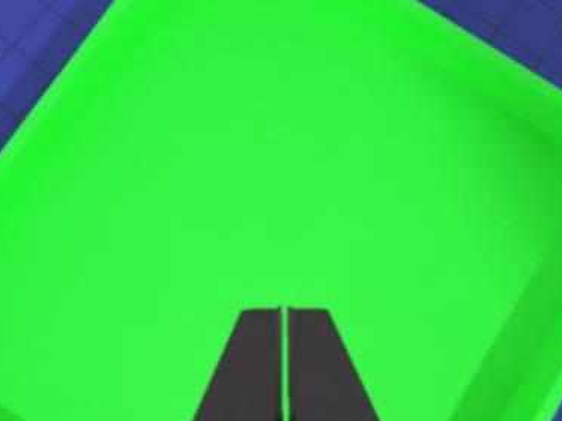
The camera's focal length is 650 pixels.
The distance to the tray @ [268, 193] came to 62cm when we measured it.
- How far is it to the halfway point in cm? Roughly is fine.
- 31cm.
